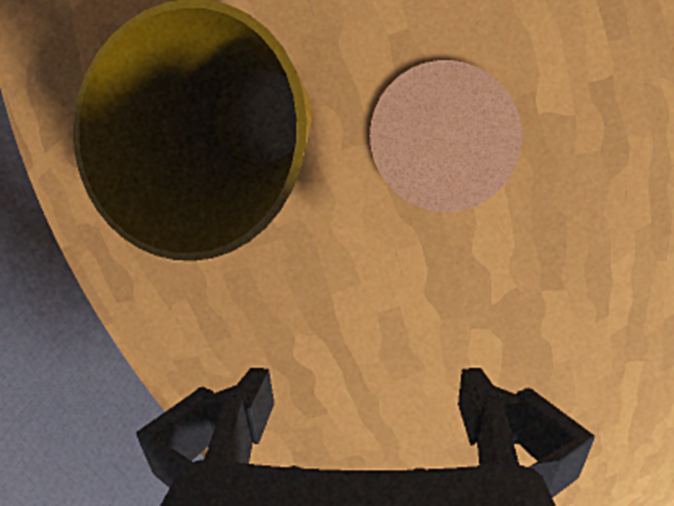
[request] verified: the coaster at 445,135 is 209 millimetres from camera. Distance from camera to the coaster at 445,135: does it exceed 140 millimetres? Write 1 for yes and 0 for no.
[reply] 1
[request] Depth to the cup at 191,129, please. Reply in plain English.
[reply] The depth of the cup at 191,129 is 191 millimetres.
